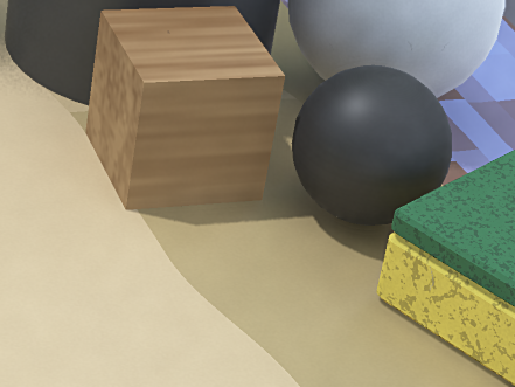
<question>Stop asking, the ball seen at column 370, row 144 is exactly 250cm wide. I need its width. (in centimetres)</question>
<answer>Roughly 4cm. The 250cm figure must have the wrong number or unit.</answer>
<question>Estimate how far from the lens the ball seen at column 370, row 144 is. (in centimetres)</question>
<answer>Looks like 44cm.</answer>
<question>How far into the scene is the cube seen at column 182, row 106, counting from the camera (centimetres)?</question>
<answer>The camera is 44cm from the cube seen at column 182, row 106.</answer>
